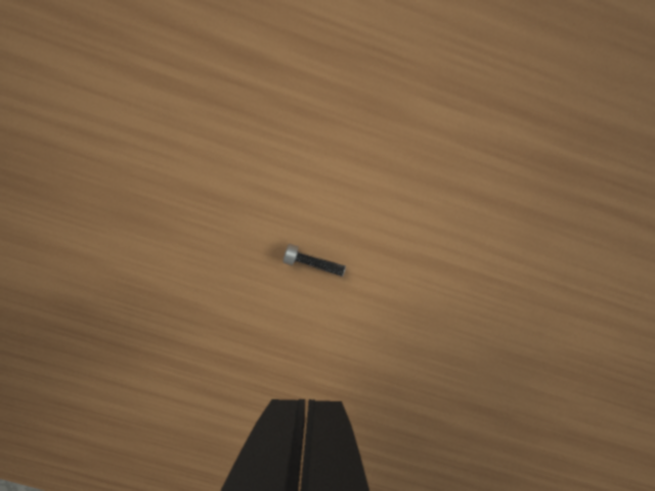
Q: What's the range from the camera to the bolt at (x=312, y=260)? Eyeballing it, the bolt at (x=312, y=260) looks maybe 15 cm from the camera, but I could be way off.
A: 17 cm
